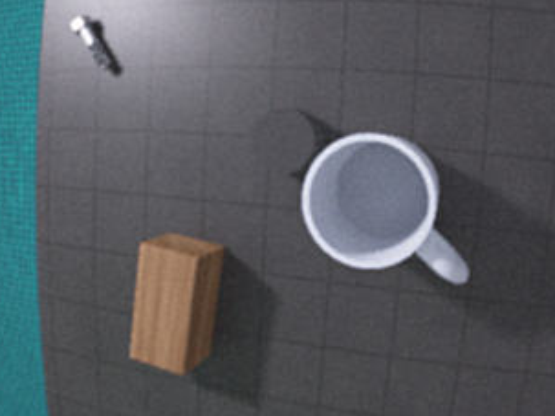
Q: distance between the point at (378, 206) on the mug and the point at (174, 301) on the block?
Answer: 15 centimetres
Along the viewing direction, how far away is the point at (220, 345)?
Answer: 42.3 centimetres
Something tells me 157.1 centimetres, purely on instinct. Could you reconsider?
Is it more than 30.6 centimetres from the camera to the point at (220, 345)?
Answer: yes
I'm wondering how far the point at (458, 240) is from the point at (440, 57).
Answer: 12.1 centimetres
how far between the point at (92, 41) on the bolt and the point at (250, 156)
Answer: 15.6 centimetres
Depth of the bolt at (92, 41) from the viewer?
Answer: 41.4 centimetres
